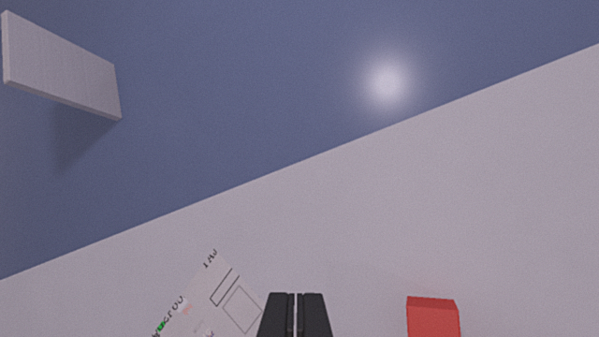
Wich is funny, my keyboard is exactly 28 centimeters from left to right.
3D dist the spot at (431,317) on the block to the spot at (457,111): 16 centimeters
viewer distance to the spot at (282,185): 30 centimeters
